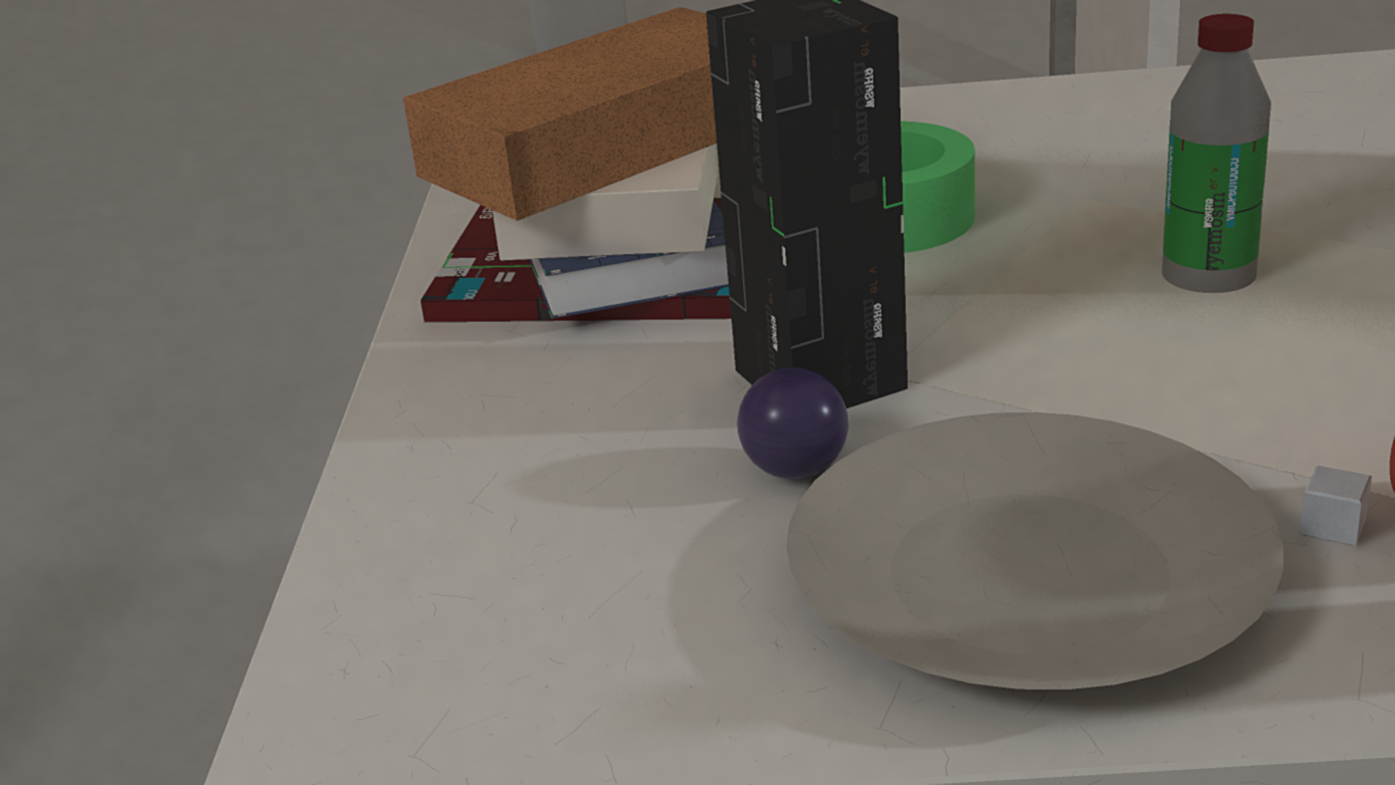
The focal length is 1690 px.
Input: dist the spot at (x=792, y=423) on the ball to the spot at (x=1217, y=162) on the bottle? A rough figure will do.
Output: Just about 32 centimetres.
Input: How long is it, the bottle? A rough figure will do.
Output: 16 centimetres.
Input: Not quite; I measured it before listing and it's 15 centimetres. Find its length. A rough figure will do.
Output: Using the given value, 15 centimetres.
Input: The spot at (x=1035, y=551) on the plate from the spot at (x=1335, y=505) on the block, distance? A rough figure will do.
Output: I get 13 centimetres.
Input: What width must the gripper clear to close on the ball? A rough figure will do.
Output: 5 centimetres
